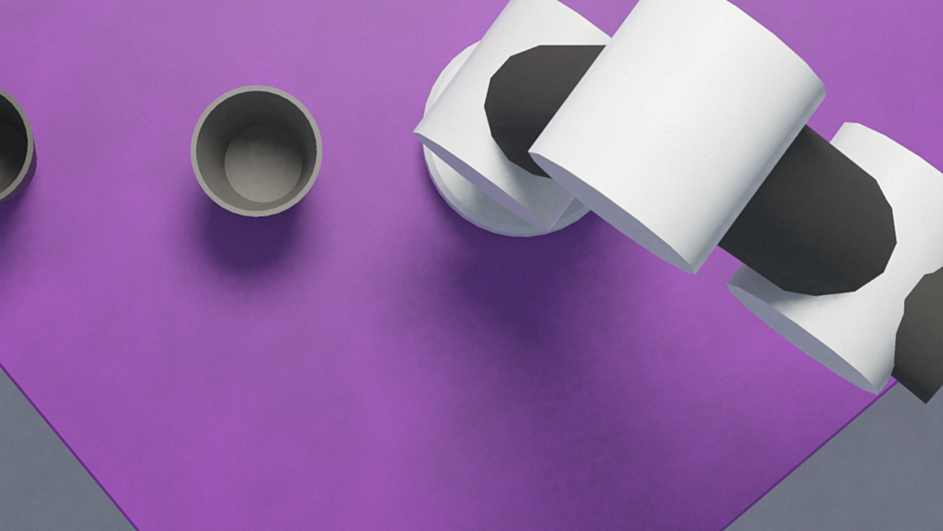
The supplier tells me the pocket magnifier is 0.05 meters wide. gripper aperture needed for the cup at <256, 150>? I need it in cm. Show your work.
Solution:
Distance ≈ 165.4 cm
Edges: (191, 151), (321, 151)
Size in pixels = 321 - 191 = 130 px
Focal length ≈ 2890 px
True size = distance * size in pixels / focal length = 165.4 * 130 / 2890 = 7.4 cm
